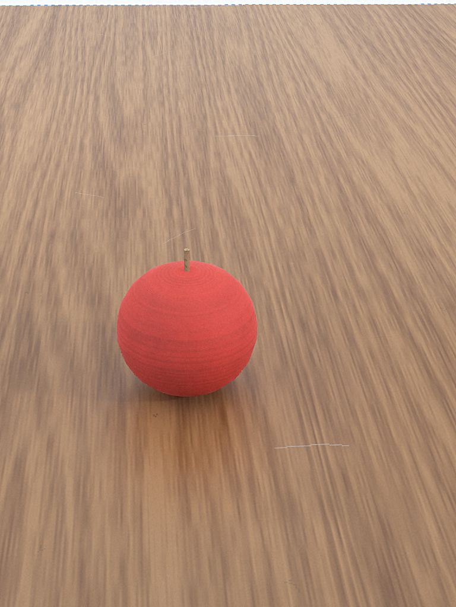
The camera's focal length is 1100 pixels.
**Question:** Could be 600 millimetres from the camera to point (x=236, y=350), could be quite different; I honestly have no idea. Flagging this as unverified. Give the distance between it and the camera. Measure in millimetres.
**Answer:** About 472 millimetres.

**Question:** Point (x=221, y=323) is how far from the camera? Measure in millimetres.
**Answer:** About 466 millimetres.

